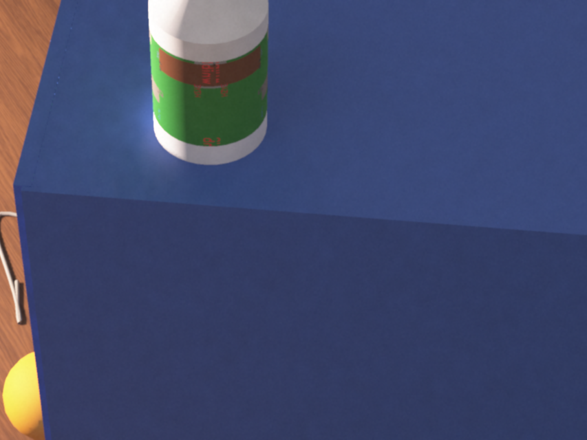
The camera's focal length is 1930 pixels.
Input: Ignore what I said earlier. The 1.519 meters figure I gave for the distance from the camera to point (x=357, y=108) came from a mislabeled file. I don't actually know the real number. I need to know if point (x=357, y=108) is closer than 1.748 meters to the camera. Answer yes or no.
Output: Yes.
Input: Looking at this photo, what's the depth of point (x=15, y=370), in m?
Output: Around 1.558 meters.
